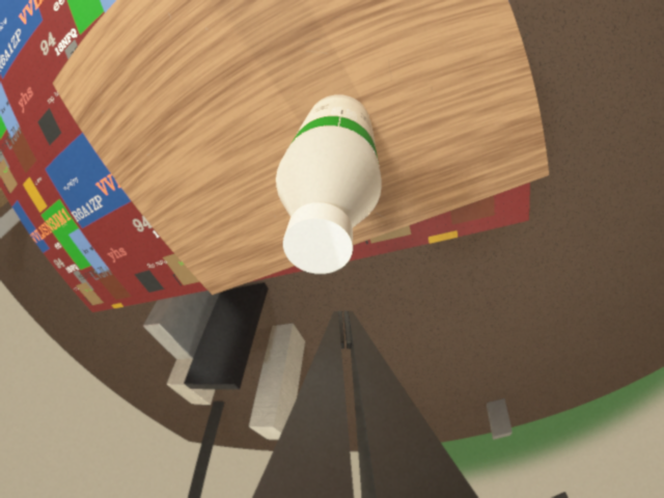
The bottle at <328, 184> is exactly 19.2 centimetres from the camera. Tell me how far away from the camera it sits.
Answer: 19.2 centimetres
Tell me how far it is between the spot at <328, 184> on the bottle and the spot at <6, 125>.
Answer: 75.2 centimetres
